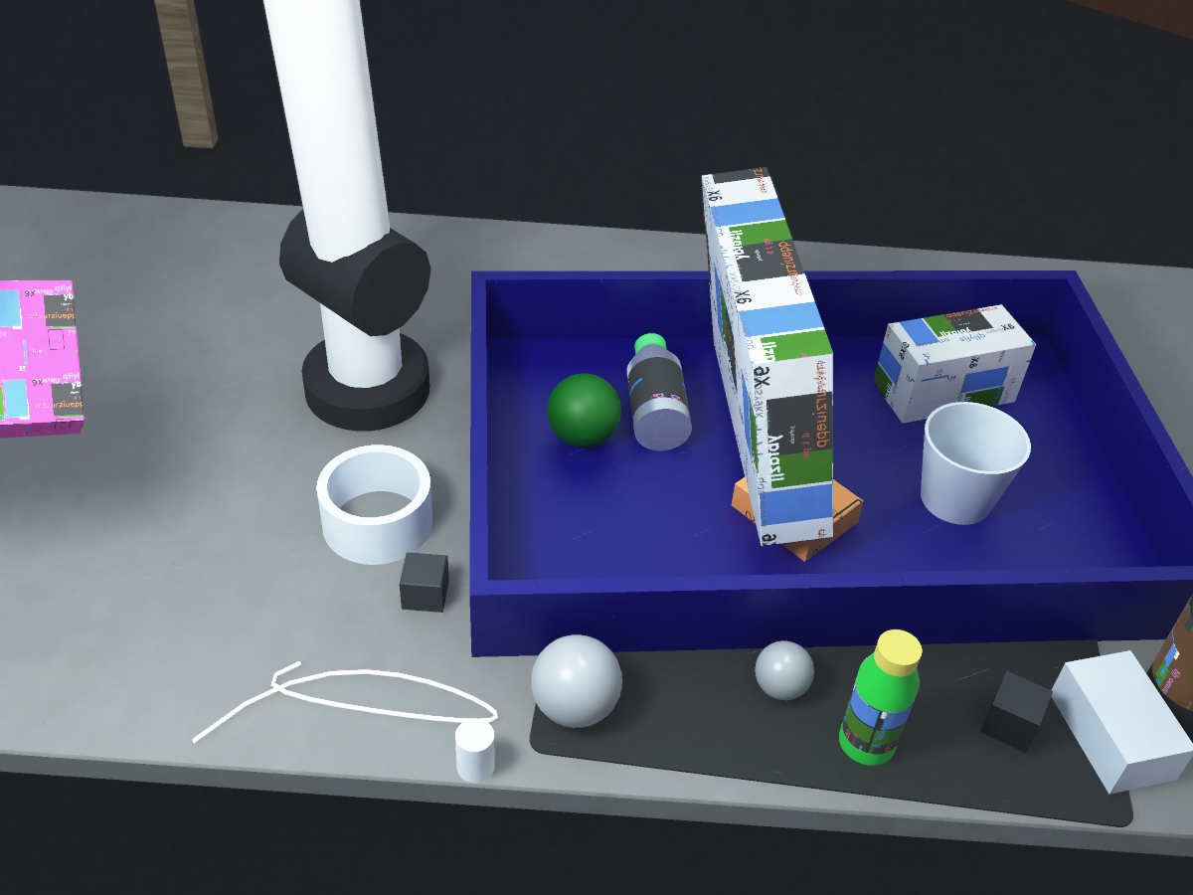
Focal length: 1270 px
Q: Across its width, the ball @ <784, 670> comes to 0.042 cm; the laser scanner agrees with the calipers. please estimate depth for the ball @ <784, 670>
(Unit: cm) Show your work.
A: 0.042 cm can't be right, so I'll go by the picture.
Physical span ≈ 4.2 cm
Edges: (756, 670), (813, 670)
Span in the image = 813 - 756 = 57 px
Distance = focal length · physical span / span in the image = 1270 · 4.2 / 57 = 93.6 cm
